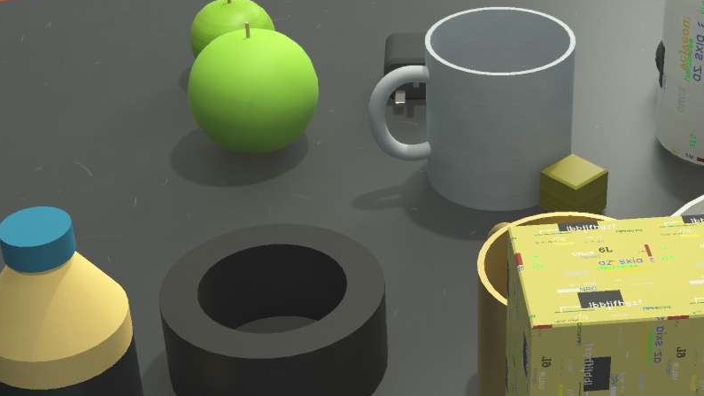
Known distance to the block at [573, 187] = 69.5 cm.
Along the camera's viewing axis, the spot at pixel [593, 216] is 56 cm out.
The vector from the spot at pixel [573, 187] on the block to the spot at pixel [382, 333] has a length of 14.1 cm.
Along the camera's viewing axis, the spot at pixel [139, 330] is 65.5 cm out.
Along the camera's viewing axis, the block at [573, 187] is 69.5 cm out.
